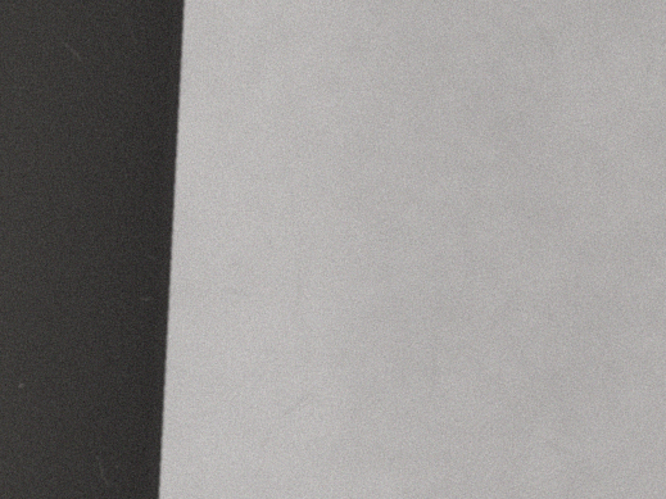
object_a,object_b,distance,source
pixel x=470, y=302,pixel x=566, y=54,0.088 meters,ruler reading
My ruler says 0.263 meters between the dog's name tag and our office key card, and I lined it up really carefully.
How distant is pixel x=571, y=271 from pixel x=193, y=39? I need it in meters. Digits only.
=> 0.144
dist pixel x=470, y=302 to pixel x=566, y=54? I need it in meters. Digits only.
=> 0.088
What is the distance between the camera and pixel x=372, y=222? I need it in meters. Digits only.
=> 0.674
